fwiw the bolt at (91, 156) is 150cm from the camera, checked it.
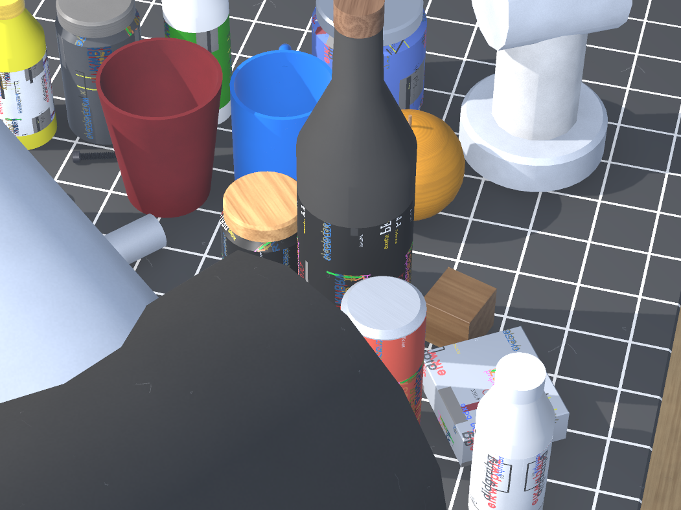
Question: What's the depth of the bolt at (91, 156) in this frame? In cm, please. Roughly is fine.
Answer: 150cm

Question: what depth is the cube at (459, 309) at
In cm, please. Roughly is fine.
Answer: 134cm

